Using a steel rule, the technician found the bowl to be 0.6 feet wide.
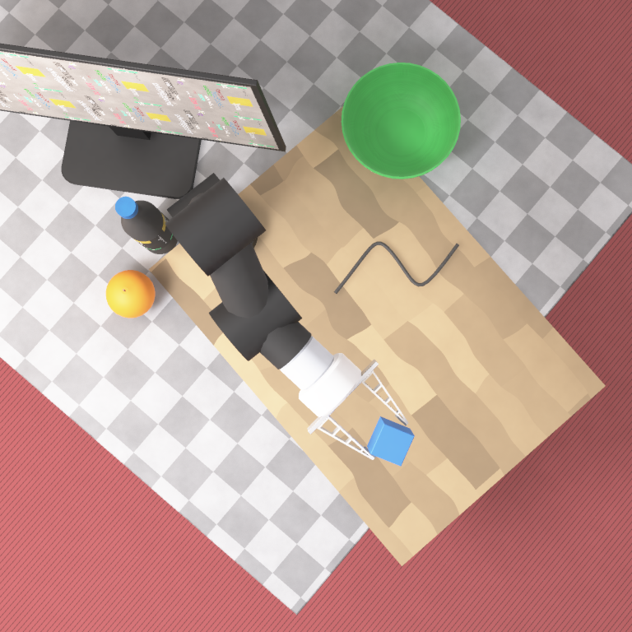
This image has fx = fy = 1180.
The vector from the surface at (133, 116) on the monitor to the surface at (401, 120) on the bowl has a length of 1.4 feet.
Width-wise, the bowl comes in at 0.6 feet.
